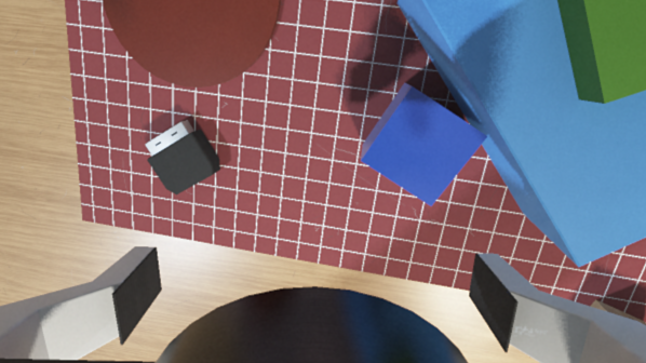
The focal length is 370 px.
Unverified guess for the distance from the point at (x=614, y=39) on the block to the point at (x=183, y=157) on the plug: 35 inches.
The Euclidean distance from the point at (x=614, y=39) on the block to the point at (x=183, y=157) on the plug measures 7.8 inches.
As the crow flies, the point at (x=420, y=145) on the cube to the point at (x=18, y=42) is 9.5 inches.
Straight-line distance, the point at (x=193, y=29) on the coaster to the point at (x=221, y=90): 1.3 inches.
